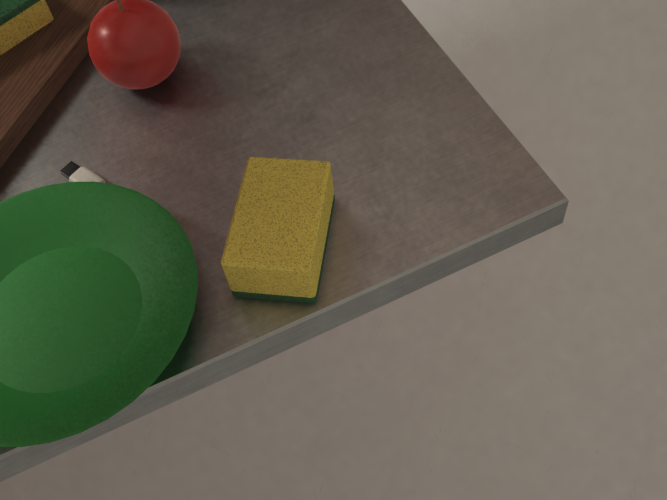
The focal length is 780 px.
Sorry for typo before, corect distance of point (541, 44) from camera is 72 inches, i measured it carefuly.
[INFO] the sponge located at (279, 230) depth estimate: 22.9 inches
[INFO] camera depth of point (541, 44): 72 inches
